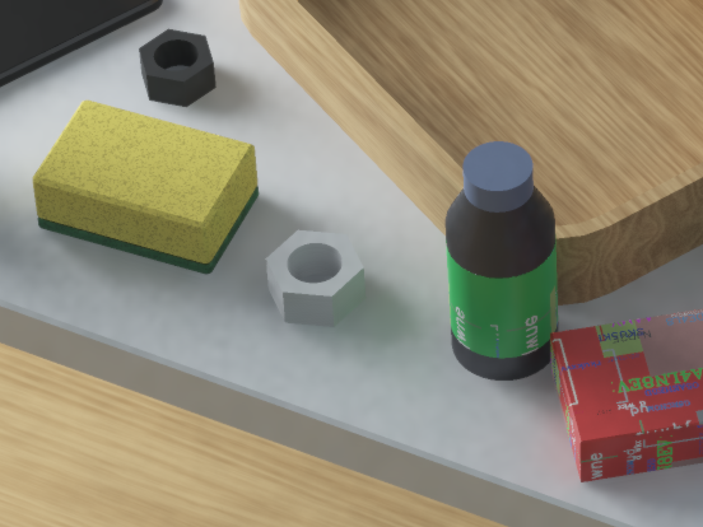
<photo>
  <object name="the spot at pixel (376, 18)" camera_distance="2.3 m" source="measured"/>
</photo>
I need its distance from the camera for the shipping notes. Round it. 2.3 m
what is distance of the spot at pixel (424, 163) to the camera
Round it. 2.2 m
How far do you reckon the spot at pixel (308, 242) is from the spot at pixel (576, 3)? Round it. 0.2 m
